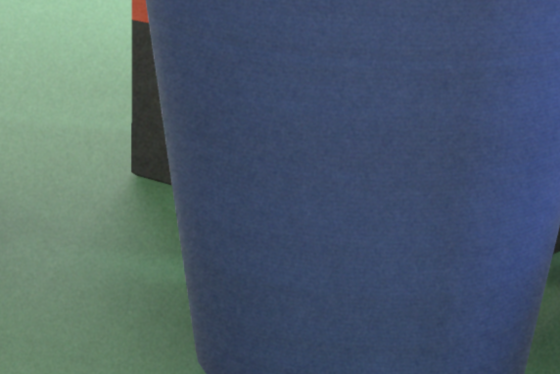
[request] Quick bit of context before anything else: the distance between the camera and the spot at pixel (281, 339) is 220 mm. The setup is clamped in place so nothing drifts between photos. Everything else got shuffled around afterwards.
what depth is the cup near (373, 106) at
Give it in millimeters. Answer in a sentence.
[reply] That's 202 mm.
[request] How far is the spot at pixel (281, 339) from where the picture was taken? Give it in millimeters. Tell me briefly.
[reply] Depth: 220 mm.
